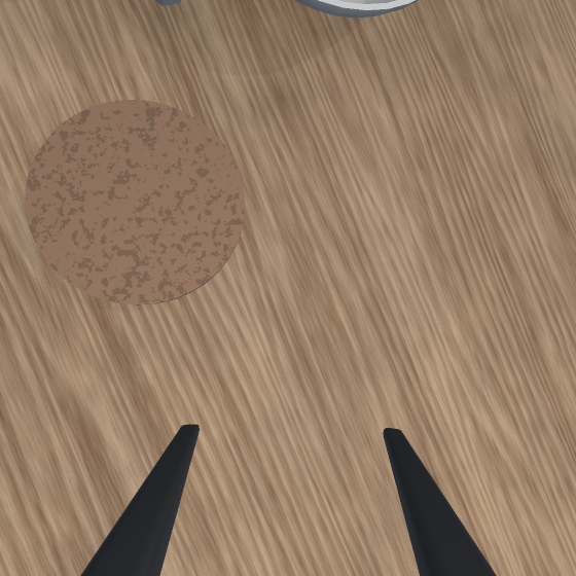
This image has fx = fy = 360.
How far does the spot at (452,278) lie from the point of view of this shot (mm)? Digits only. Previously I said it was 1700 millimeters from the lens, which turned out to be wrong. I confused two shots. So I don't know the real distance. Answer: 203
